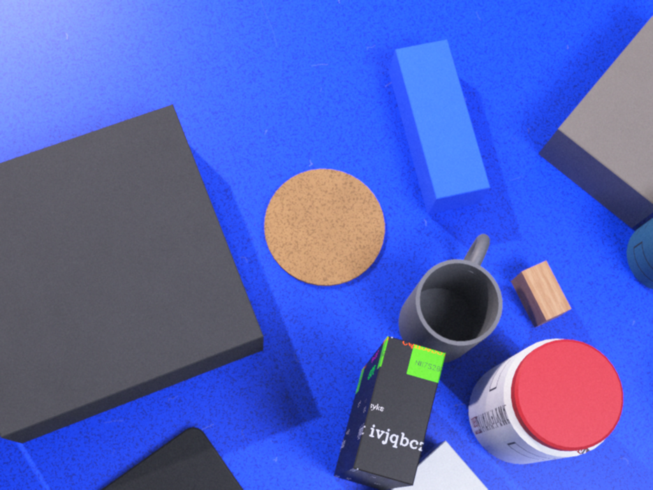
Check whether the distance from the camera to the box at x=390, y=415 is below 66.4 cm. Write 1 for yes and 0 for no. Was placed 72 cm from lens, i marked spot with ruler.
0
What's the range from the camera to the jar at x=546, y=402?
75.7 cm
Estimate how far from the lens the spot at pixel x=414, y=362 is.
73.1 cm
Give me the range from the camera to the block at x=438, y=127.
92.8 cm
